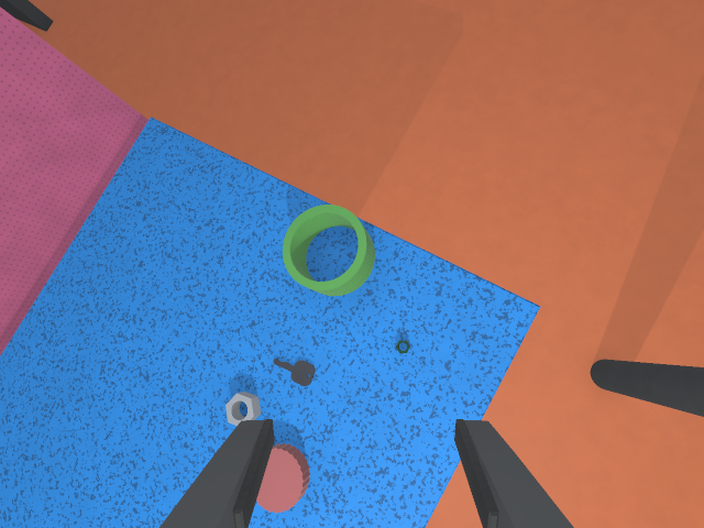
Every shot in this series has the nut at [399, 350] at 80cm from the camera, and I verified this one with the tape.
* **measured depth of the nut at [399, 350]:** 80cm
